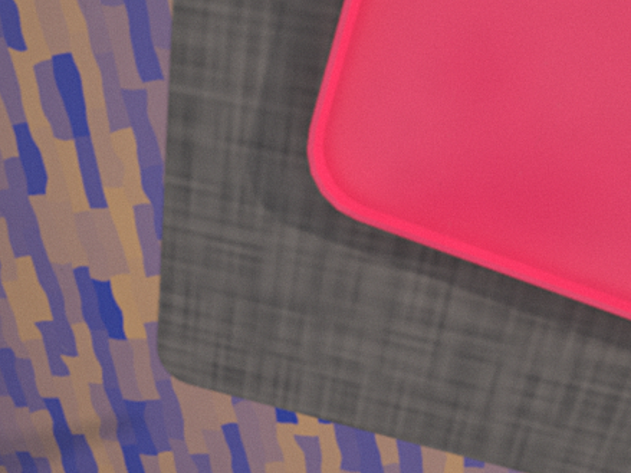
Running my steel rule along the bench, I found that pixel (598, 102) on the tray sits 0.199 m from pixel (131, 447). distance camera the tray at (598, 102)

0.133 m from the camera.

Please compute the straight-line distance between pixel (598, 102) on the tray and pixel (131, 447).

You said it's 0.199 m.

